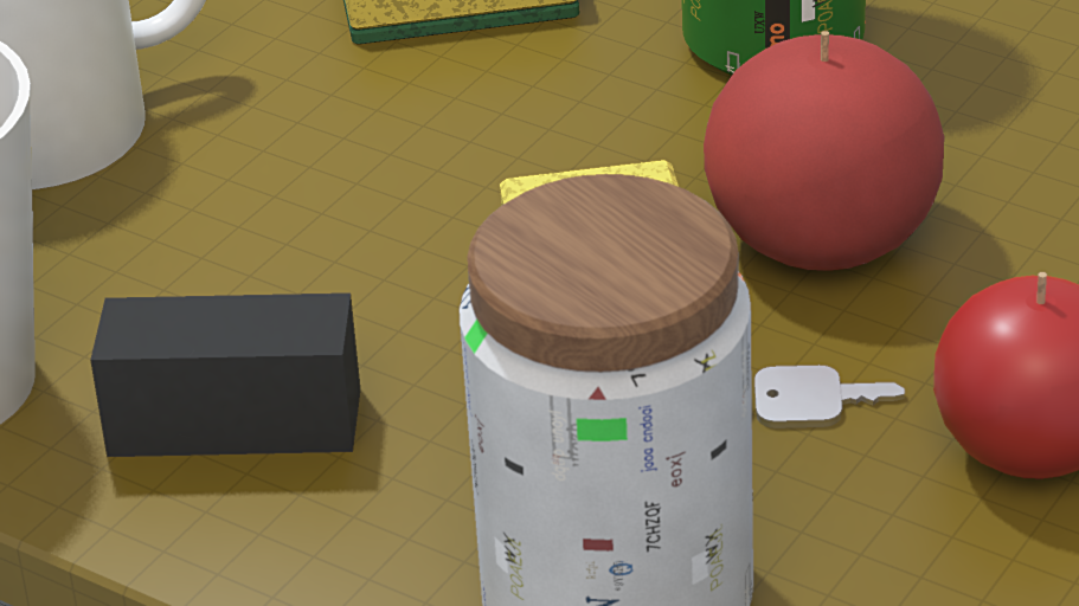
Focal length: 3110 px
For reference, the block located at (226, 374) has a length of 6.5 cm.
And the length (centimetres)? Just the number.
6.5
